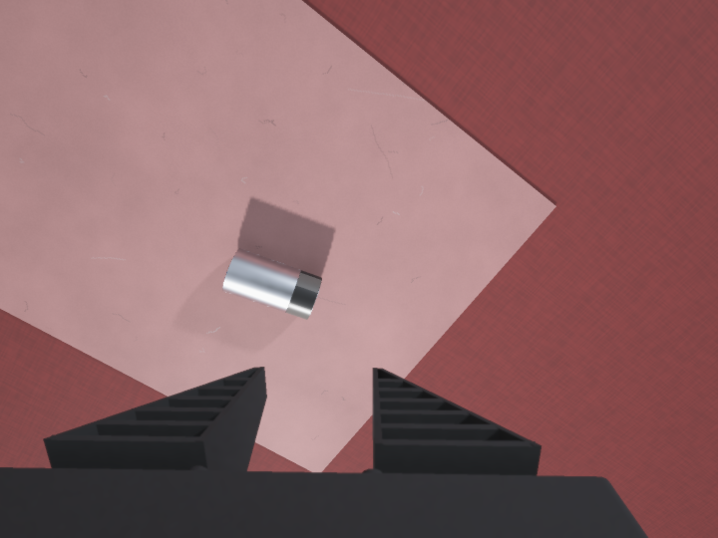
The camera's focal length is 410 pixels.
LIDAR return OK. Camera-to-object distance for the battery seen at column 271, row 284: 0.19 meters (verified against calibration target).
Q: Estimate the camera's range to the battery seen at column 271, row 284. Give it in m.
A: 0.19 meters
